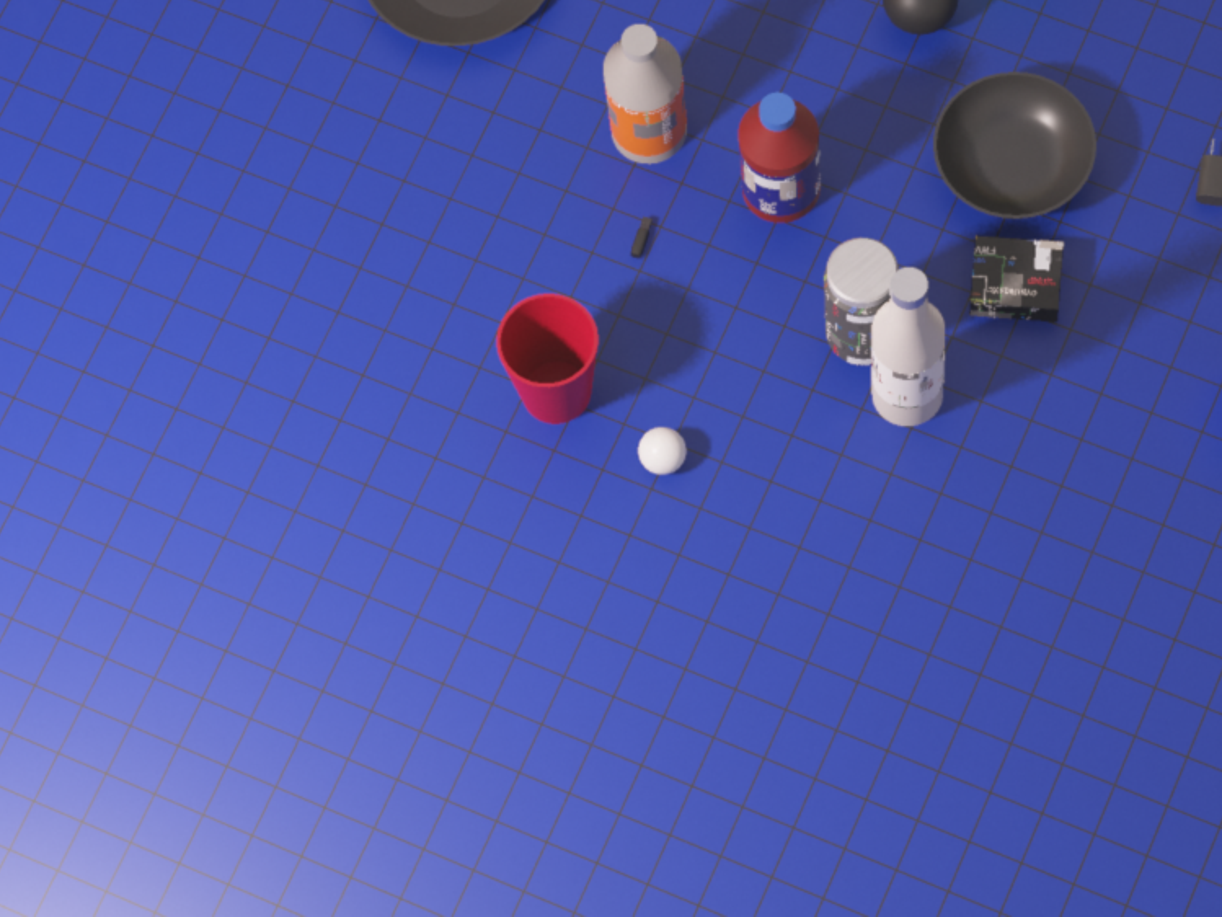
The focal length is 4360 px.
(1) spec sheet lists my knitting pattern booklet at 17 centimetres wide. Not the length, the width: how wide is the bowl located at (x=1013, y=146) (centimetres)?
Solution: 14 centimetres
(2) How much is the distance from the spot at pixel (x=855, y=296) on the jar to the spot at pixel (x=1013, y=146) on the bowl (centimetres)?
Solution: 27 centimetres
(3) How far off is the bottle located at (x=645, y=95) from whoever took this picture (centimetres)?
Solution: 371 centimetres
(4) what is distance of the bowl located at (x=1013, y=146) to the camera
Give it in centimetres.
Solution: 379 centimetres
